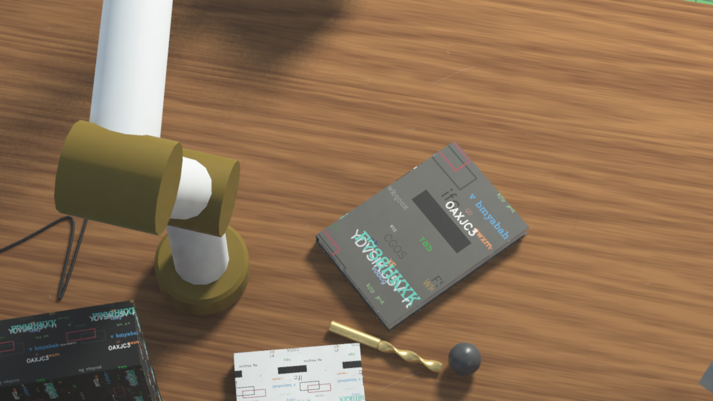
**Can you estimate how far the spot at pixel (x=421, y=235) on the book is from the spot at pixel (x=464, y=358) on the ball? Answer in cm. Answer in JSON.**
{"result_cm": 14}

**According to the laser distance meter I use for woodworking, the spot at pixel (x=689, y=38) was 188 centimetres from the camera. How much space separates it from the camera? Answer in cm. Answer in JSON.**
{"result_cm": 188}

